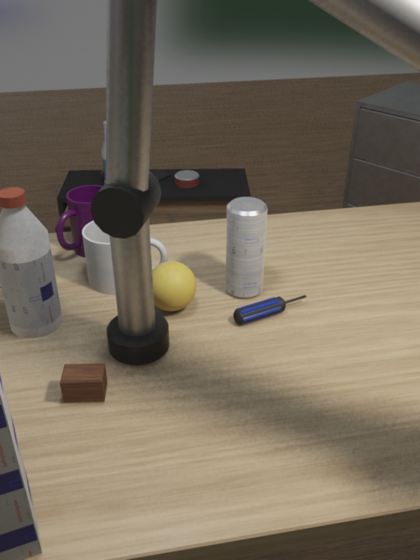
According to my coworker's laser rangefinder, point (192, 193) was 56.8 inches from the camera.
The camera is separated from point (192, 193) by 56.8 inches.
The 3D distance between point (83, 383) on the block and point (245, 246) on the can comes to 8 inches.
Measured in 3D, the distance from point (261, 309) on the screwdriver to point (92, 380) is 7.1 inches.
